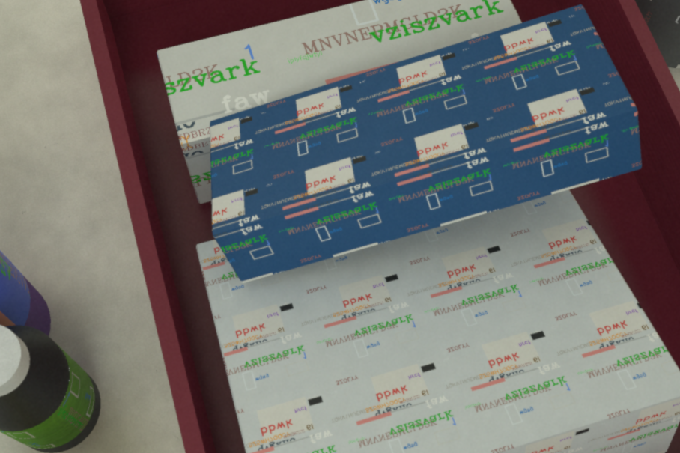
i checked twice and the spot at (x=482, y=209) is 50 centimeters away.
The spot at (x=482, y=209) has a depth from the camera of 50 centimeters.
